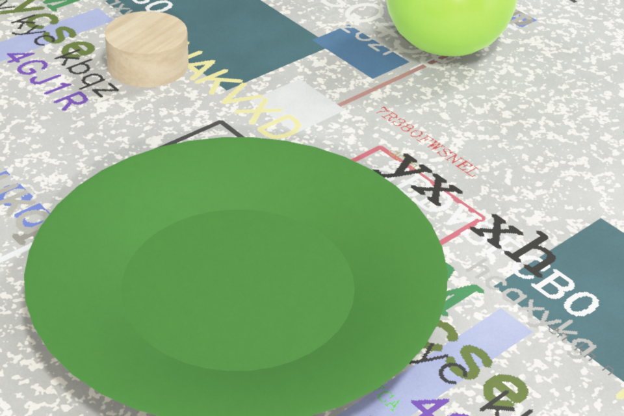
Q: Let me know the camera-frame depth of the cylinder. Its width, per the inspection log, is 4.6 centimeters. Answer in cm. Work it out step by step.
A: True size ~ 4.6 cm (given)
Edge pixels: (106, 50), (187, 47)
Size in pixels = sqrt((187 - 106)**2 + (50 - 47)**2) = 81 px
Focal length ~ 1120 px
Depth = focal length * true size / size in pixels = 1120 * 4.6 / 81 = 63.6 cm
